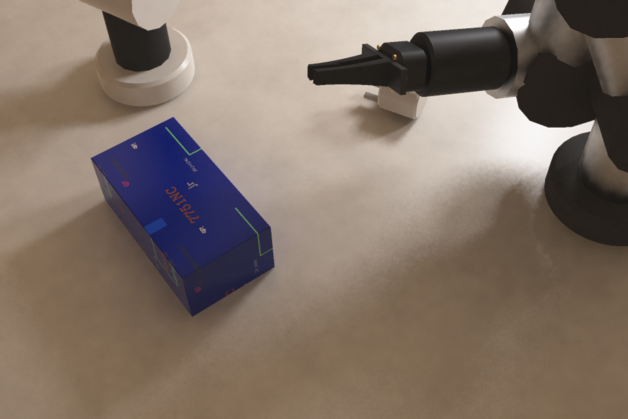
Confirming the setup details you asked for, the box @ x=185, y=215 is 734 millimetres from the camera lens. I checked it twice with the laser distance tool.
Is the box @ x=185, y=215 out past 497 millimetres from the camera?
Yep.
